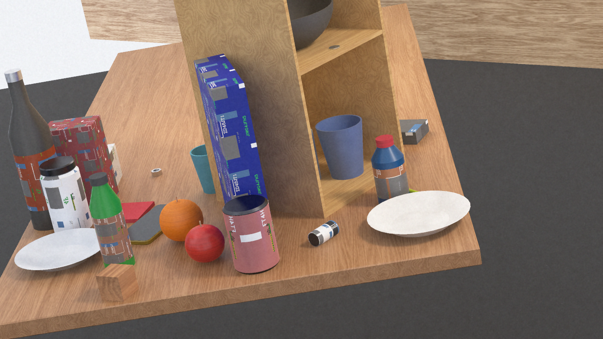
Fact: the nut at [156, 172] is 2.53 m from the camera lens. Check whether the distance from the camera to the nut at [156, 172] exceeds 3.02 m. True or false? False.
